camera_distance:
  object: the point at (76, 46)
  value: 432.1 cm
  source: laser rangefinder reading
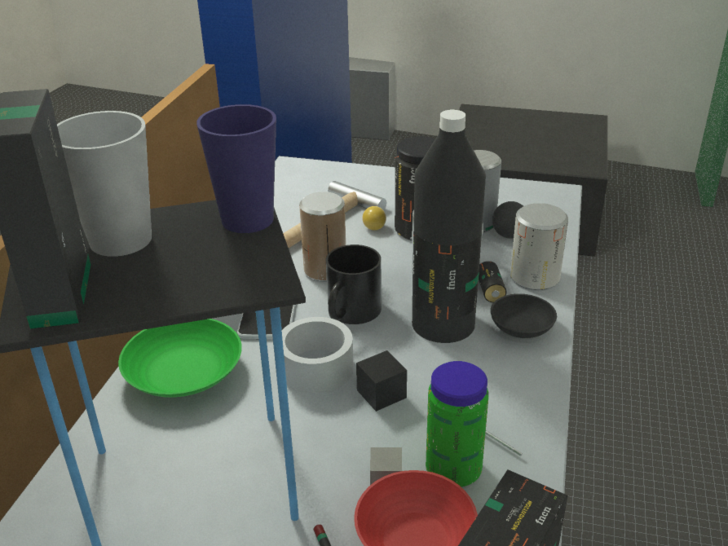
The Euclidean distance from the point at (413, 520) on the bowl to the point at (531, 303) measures 40.9 cm.
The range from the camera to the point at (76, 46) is 432.1 cm.
